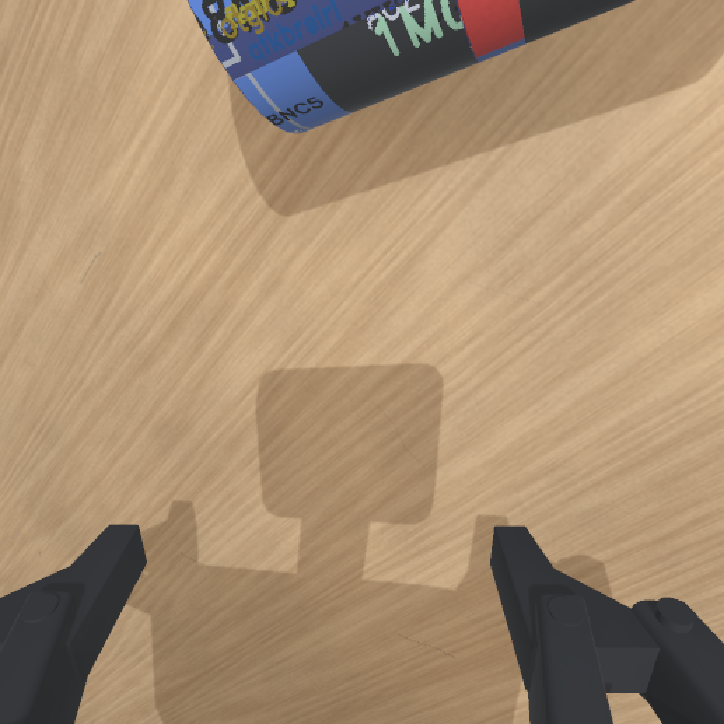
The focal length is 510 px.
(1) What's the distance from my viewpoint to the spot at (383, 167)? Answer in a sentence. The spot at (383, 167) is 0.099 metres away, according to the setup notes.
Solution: The distance between the lens and the spot at (383, 167) is 0.099 metres.
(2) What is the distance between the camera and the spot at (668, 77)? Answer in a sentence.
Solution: Measured from the camera, the spot at (668, 77) is 0.081 metres away.
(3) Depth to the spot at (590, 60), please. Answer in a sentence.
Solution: Along the camera's viewing axis, the spot at (590, 60) is 0.083 metres out.
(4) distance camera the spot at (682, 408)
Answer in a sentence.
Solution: The range from the camera to the spot at (682, 408) is 0.101 metres.
